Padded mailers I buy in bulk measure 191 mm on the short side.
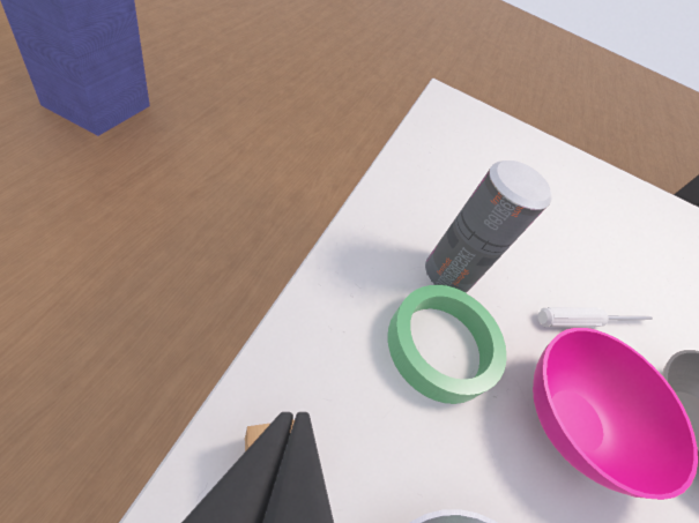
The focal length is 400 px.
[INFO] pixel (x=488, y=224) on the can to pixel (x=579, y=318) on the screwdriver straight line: 166 mm
